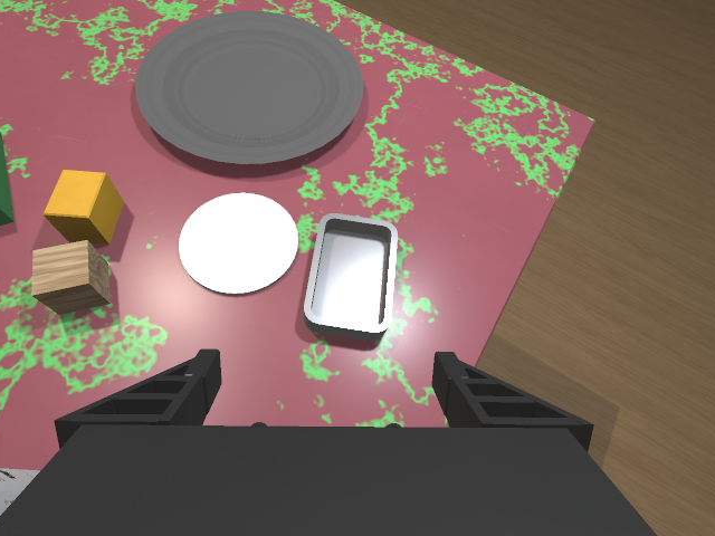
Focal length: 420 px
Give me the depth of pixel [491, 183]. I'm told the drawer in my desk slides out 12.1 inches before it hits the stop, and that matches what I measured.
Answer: Roughly 16.9 inches.
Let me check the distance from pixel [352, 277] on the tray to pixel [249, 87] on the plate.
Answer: Roughly 9.9 inches.
